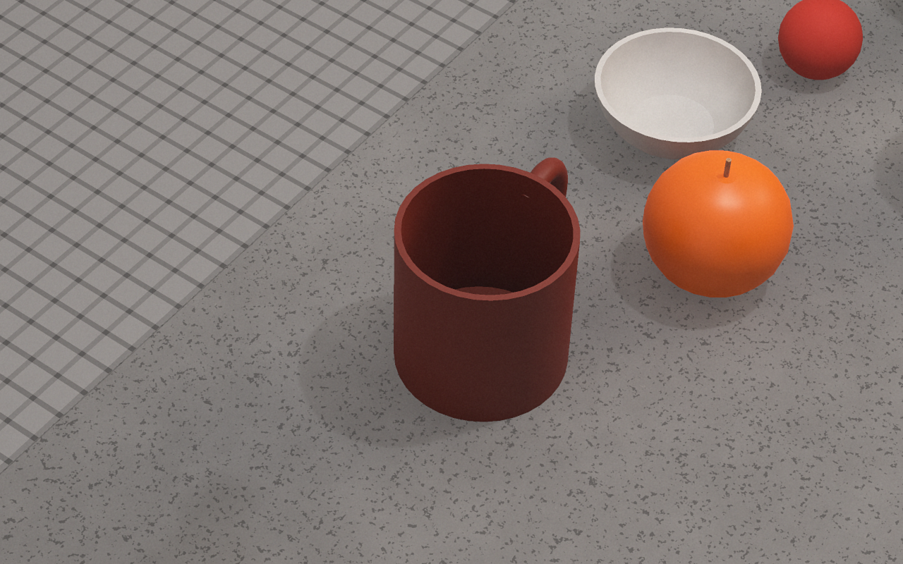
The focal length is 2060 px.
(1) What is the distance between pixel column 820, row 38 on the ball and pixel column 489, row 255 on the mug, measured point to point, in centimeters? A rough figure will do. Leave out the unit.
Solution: 22
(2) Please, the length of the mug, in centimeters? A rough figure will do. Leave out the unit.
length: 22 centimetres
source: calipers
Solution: 22
